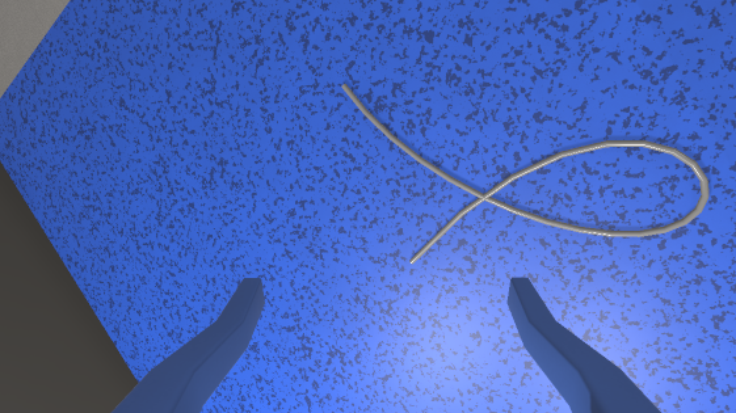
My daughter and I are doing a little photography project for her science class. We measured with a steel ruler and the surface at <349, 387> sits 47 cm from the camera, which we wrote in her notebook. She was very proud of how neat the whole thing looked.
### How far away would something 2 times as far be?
94 cm

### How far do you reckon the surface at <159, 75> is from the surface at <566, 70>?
39 cm

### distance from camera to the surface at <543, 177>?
33.5 cm

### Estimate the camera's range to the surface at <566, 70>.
30.9 cm

